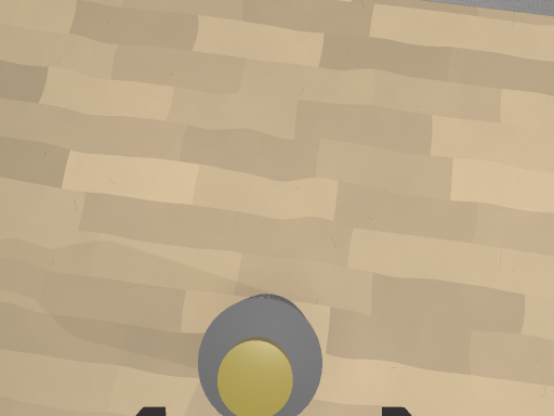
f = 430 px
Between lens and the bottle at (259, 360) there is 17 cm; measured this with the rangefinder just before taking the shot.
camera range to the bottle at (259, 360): 17 cm
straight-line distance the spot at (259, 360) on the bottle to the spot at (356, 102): 22 cm
